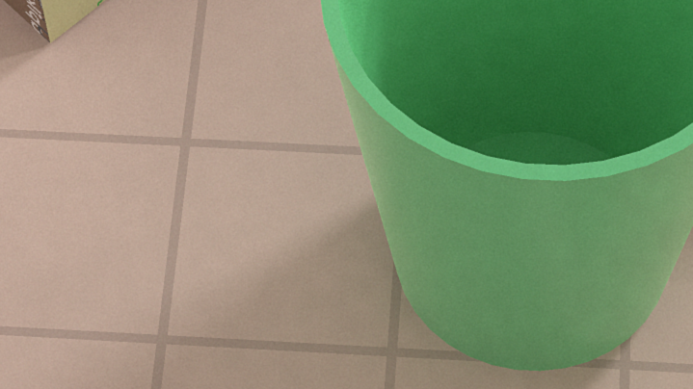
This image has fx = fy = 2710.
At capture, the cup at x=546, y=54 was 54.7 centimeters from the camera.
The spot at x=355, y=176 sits 56.8 centimeters from the camera.
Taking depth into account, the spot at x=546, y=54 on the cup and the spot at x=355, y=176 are 5 centimeters apart.
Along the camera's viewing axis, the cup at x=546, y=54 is 54.7 centimeters out.
